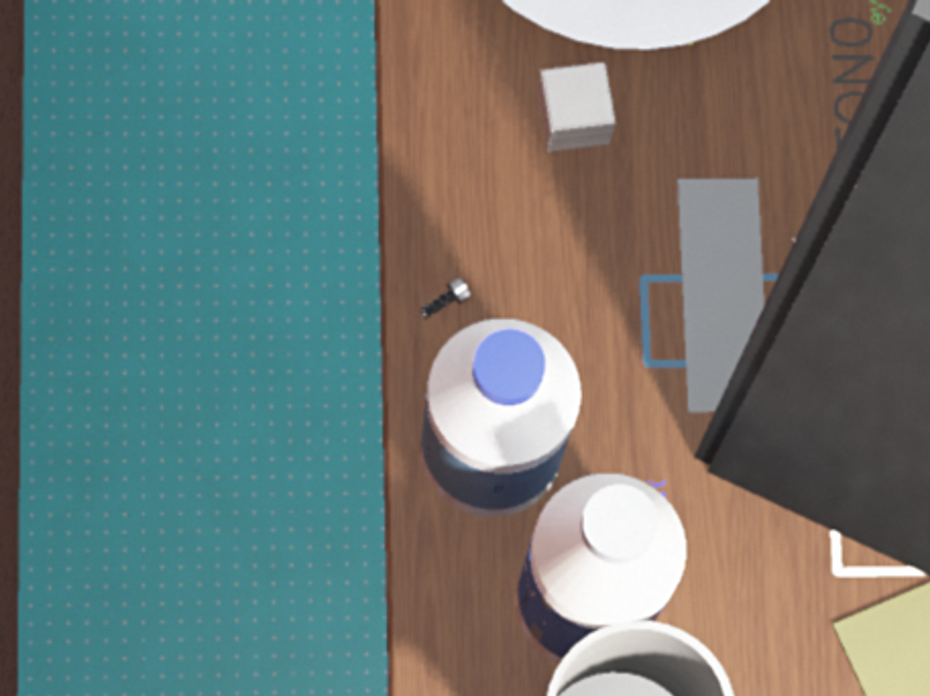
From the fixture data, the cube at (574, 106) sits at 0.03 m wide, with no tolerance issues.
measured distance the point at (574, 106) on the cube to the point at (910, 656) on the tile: 0.26 m.
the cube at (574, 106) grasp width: 0.03 m.
